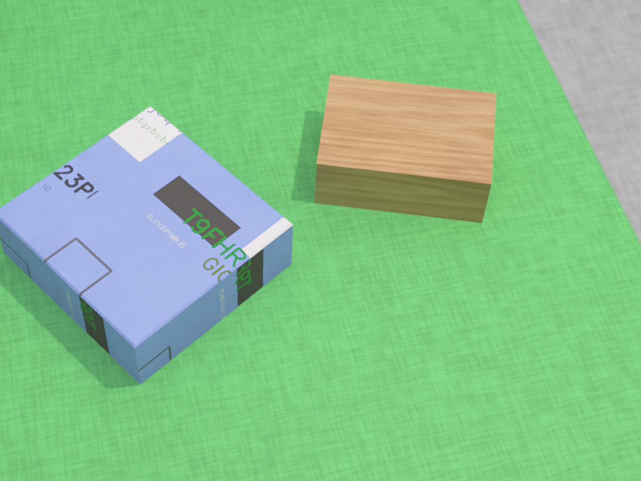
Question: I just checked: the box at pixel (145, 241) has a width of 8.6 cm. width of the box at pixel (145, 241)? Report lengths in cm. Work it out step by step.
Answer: True size = 8.6 cm (from the question)
So the width is 8.6 cm.
